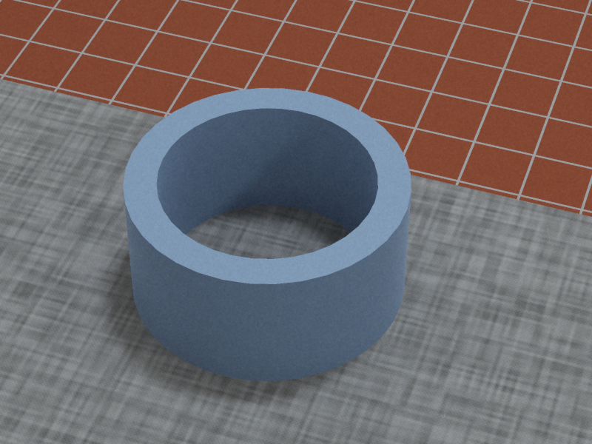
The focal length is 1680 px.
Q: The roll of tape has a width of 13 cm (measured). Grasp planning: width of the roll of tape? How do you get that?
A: True size ≈ 13.0 cm (from the question)
So the width is 13.0 cm.
